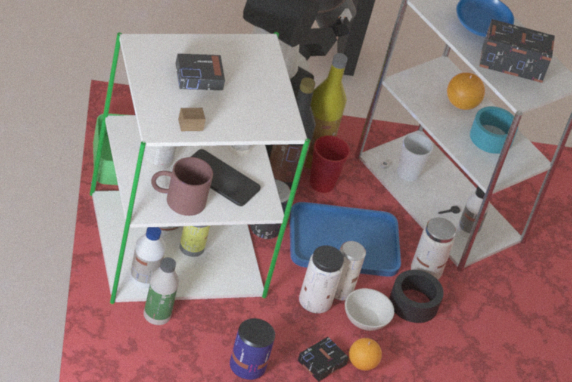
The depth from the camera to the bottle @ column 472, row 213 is 4.3 m.
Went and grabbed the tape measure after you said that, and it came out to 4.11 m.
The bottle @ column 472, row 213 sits 4.11 m from the camera.
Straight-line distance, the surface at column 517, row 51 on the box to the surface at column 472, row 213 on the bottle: 0.43 m.
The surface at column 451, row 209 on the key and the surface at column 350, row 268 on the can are 0.38 m apart.
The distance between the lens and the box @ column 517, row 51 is 3.81 m.
